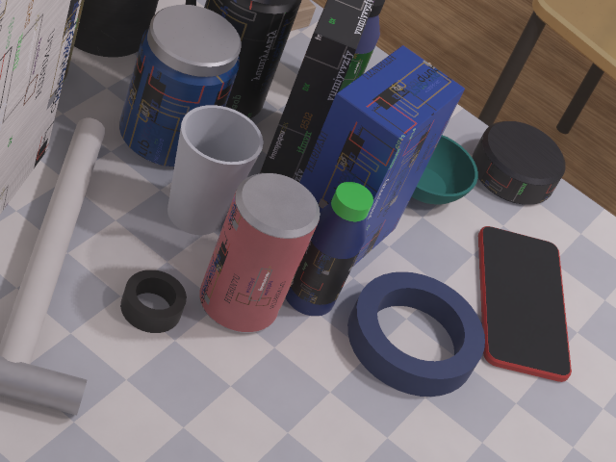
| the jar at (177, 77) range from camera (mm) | 1131 |
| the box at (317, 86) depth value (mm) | 1151 |
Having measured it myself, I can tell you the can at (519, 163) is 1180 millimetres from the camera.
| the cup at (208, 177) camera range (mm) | 1004 |
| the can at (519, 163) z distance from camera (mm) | 1180 |
